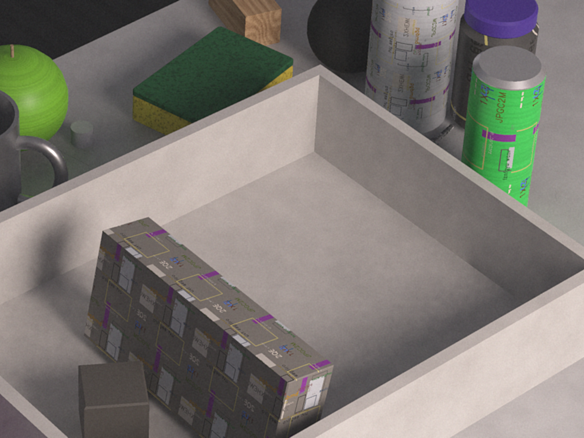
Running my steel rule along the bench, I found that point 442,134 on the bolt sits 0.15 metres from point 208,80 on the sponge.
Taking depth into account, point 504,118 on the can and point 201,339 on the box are 0.24 metres apart.
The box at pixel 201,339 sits 1.21 metres from the camera.
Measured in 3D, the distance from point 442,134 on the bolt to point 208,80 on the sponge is 0.15 metres.
